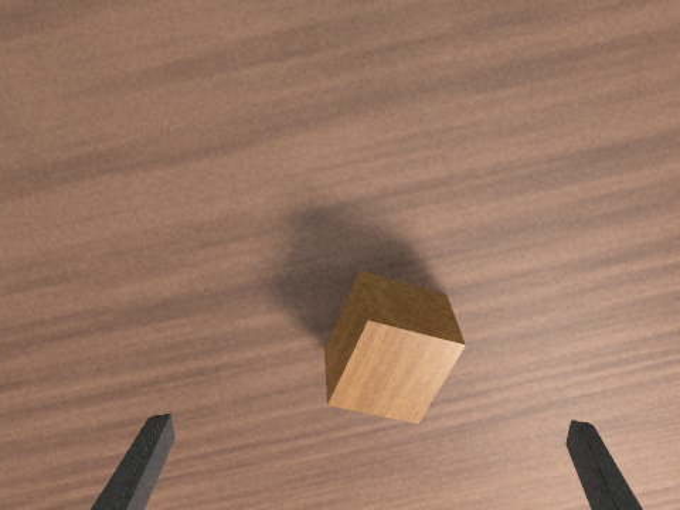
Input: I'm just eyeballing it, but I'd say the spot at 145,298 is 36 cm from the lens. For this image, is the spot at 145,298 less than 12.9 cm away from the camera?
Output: Nope
